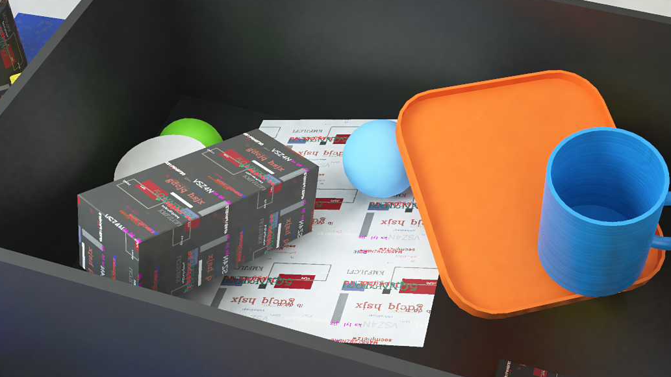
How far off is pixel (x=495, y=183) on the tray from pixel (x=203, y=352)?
28.2 centimeters.
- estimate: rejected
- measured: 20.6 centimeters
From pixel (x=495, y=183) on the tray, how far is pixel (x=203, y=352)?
20.6 centimeters.
